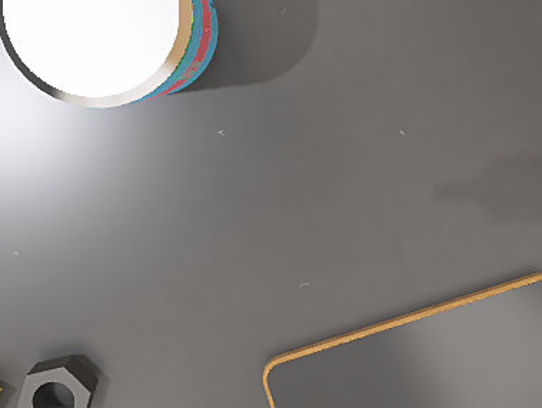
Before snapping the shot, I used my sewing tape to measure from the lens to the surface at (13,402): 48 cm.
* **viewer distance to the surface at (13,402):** 48 cm
